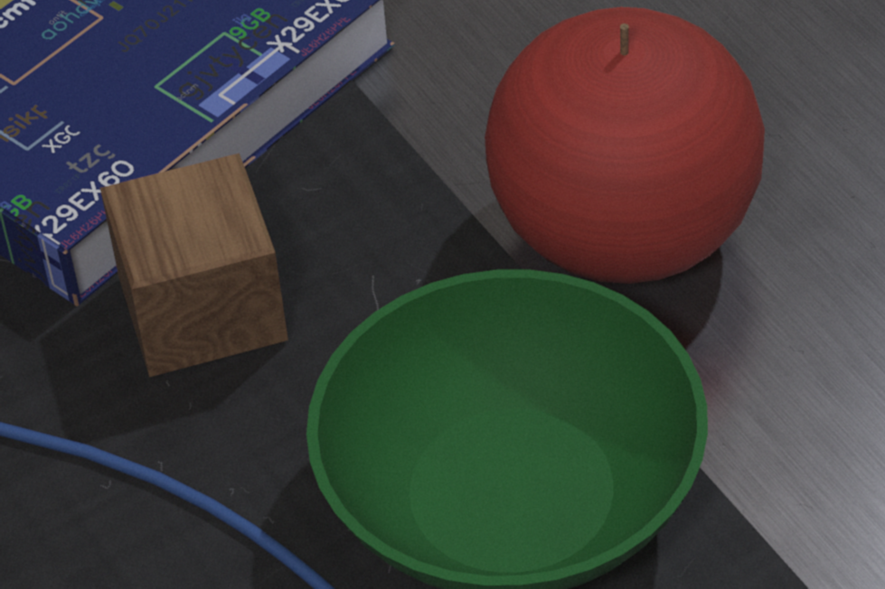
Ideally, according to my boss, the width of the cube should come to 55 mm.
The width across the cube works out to 44 mm.
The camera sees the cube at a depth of 783 mm.
